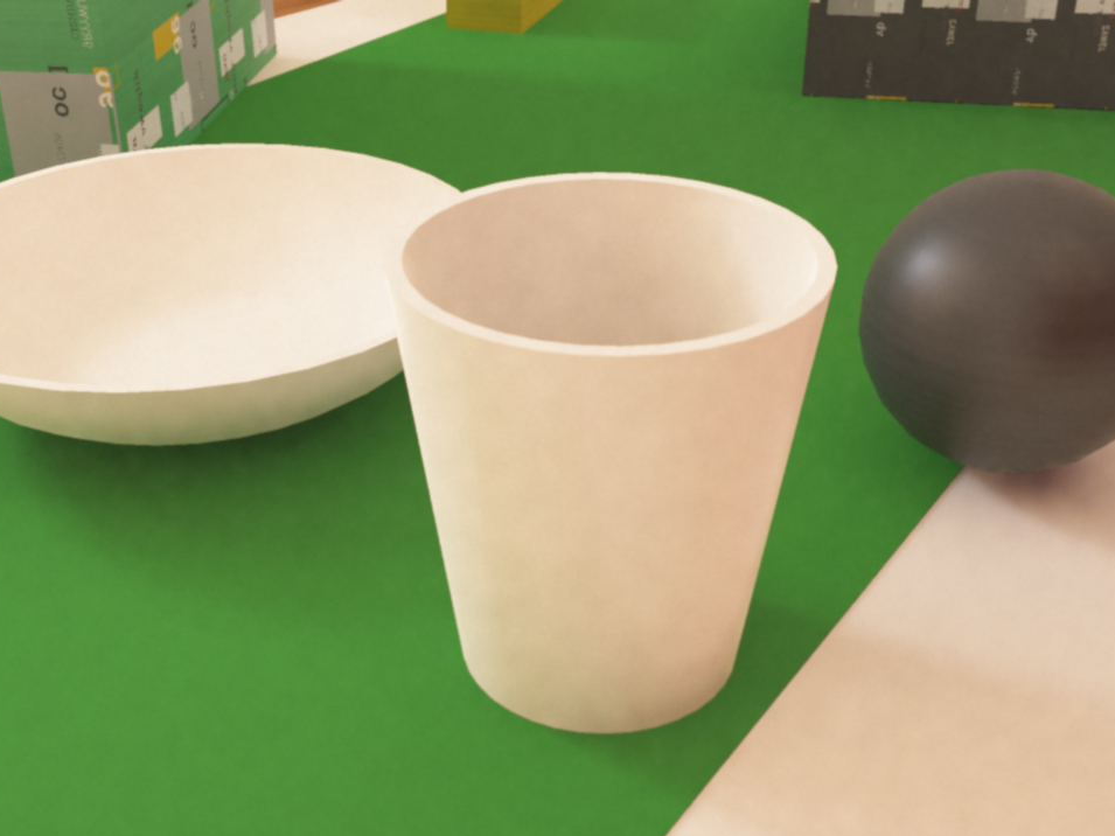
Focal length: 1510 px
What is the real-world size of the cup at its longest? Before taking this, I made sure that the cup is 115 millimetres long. 115 millimetres
